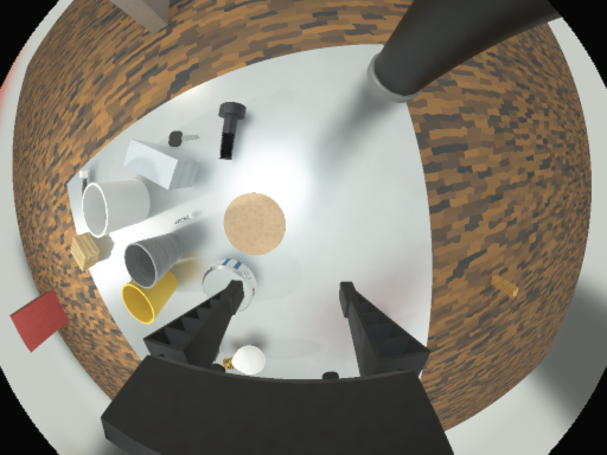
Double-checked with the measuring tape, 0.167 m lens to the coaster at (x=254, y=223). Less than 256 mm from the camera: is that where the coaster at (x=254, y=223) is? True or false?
true
